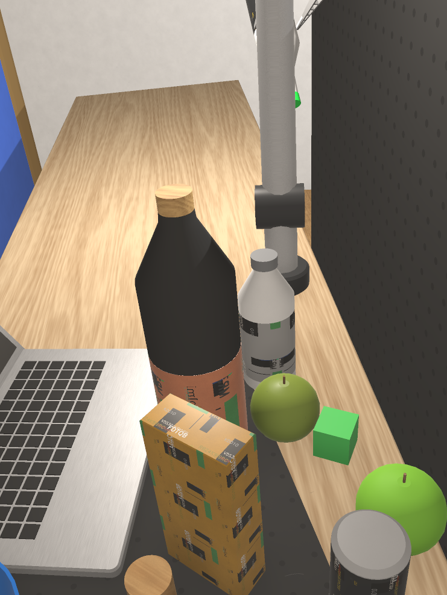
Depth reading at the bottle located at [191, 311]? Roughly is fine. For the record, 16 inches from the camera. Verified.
16 inches
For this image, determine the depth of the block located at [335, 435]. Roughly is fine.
20 inches
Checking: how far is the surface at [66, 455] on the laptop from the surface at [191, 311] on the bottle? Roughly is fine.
9 inches
